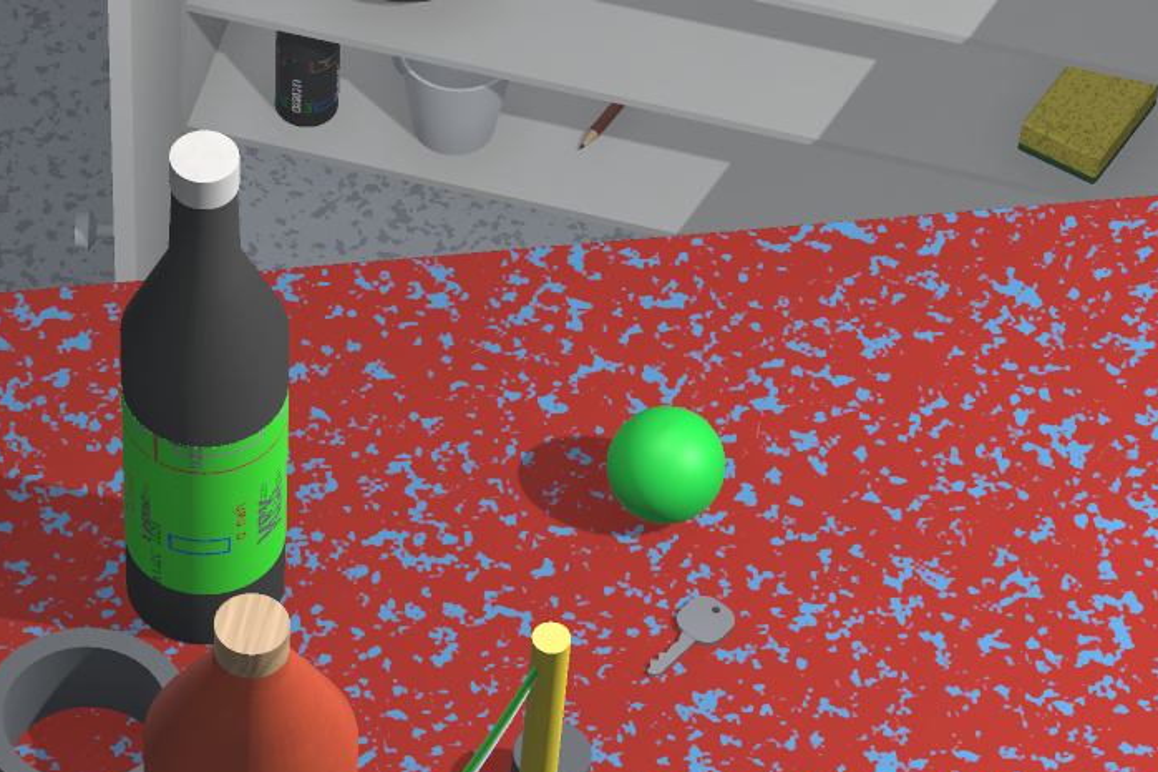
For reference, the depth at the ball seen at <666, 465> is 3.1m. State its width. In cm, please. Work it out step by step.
Depth ≈ 310.0 cm (as stated)
Edge pixels: (607, 456), (724, 473)
Size in pixels = √((724 - 607)² + (473 - 456)²) = 118 px
Focal length ≈ 4670 px
Real size = depth × size in pixels / focal length = 310.0 × 118 / 4670 = 7.8 cm
